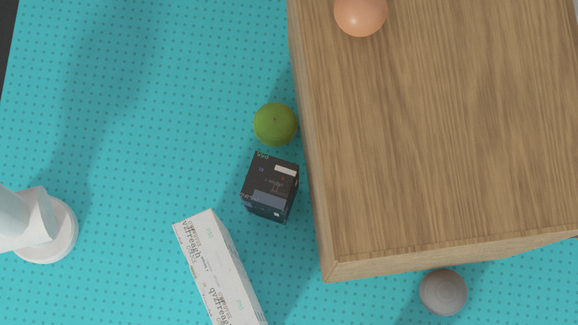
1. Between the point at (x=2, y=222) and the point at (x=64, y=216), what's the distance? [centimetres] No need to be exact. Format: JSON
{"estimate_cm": 24}
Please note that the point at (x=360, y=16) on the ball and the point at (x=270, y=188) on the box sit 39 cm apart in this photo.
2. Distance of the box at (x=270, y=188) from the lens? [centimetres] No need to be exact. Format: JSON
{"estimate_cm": 126}
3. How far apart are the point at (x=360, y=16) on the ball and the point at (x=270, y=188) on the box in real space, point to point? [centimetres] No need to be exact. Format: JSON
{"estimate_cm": 39}
